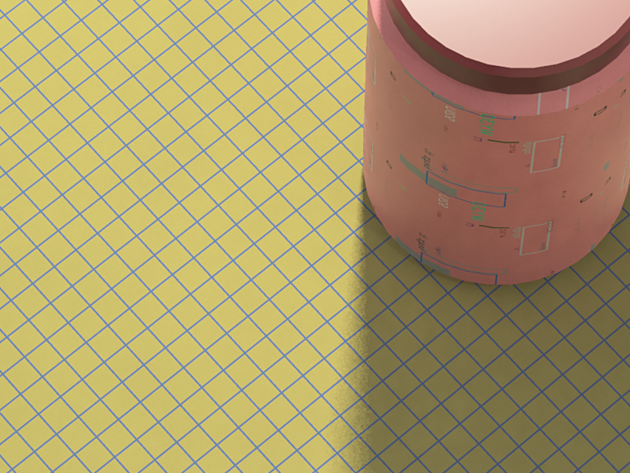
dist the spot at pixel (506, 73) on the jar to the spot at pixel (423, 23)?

Approximately 1.1 in.

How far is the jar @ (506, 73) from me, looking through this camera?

Approximately 42.5 in.

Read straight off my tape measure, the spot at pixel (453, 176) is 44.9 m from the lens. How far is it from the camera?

Roughly 44.9 in. The 44.9 m figure must have the wrong number or unit.

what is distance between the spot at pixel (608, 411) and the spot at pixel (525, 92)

Approximately 5.8 in.

